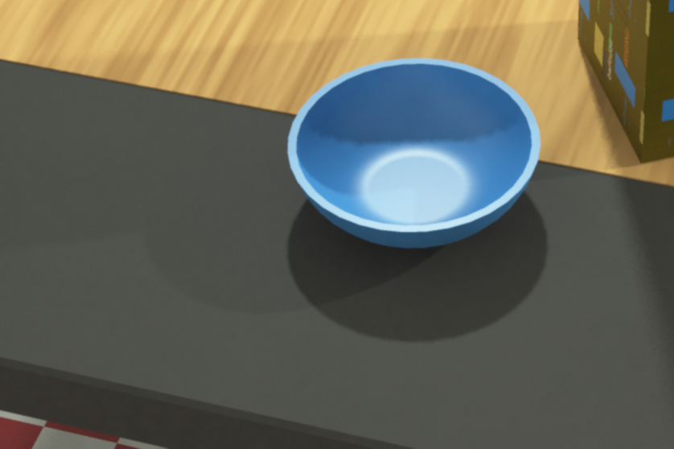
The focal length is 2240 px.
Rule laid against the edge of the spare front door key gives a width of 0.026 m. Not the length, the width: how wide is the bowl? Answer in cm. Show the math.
Depth ≈ 79.1 cm
Endpoints: (288, 152), (538, 152)
Size in pixels = 538 - 288 = 250 px
Physical size = depth · size in pixels / focal length = 79.1 · 250 / 2240 = 8.8 cm
